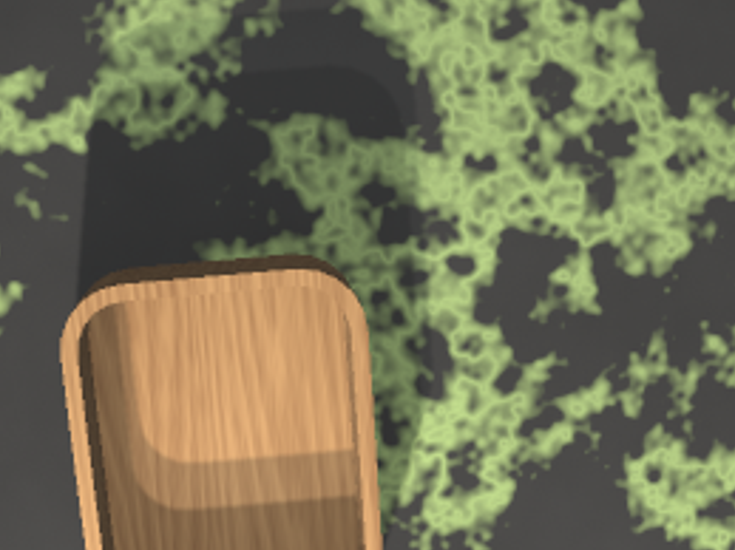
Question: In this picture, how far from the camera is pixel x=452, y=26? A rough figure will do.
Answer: That's 36cm.

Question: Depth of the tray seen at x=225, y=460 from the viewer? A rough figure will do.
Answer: Close to 37cm.

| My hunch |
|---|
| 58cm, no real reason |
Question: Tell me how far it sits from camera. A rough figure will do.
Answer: The camera is 37cm from the tray seen at x=225, y=460.

